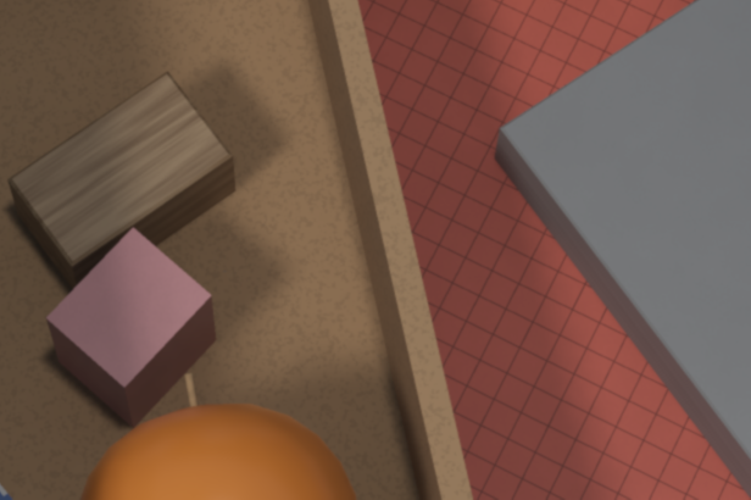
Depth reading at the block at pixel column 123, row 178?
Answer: 89.8 cm, roughly.
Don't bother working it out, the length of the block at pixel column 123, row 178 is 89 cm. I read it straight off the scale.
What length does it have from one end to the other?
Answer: About 6.5 cm, going by the photo. Is 89 cm a typo?
